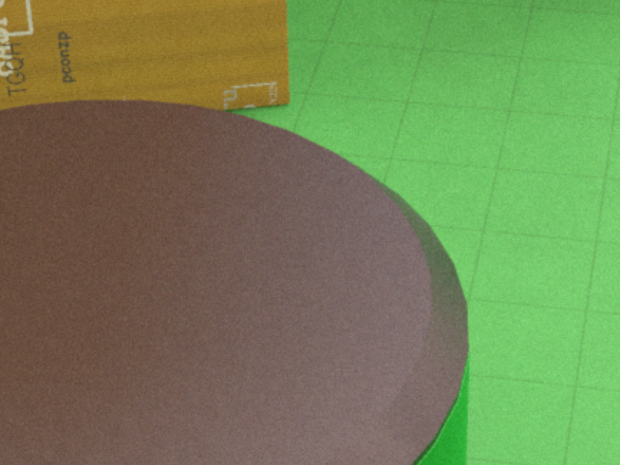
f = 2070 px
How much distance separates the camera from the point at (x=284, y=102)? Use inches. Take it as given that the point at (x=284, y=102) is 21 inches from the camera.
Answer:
21
